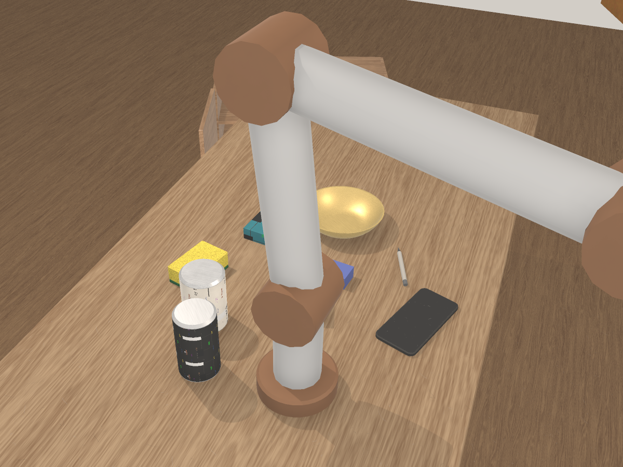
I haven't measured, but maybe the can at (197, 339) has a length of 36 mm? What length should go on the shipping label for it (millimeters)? It comes to about 131 mm.
